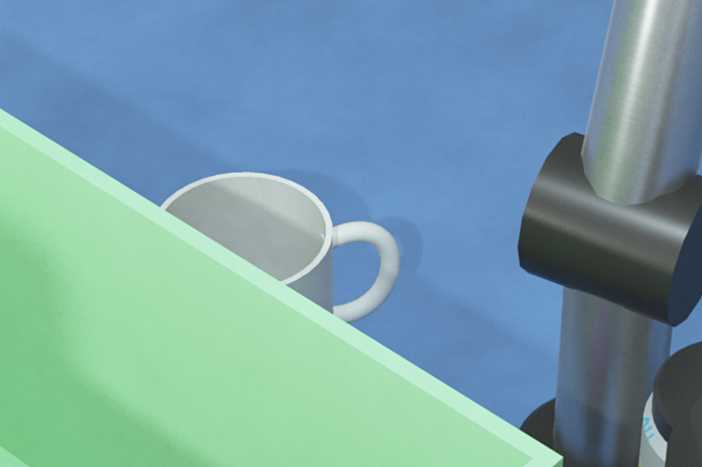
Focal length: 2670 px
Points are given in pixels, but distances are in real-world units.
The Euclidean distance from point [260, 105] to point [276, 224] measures 18.3 centimetres.
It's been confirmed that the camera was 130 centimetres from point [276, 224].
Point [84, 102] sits 146.9 centimetres from the camera.
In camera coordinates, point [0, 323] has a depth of 120.5 centimetres.
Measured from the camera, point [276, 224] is 130 centimetres away.
